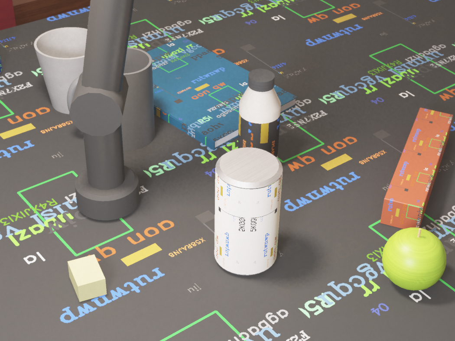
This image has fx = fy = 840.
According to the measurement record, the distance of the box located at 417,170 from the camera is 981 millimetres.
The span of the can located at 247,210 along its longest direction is 133 millimetres.
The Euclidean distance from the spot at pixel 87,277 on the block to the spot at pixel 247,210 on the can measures 171 millimetres.
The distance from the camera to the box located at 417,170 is 981 millimetres.
